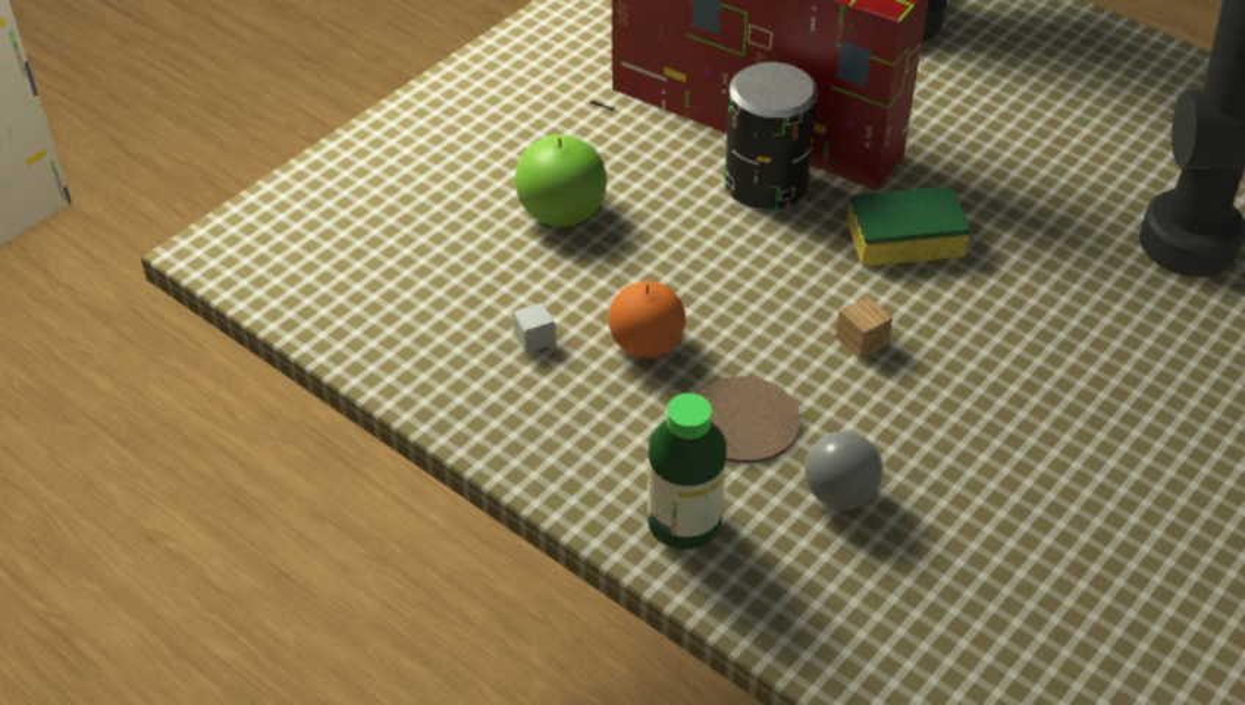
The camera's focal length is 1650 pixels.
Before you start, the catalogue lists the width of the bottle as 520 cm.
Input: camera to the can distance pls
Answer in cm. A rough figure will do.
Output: I'd estimate 138 cm.
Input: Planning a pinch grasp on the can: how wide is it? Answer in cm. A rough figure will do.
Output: Close to 7 cm.
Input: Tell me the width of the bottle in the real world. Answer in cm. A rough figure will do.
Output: That 520 cm doesn't fit this picture. I'd estimate 5 cm.
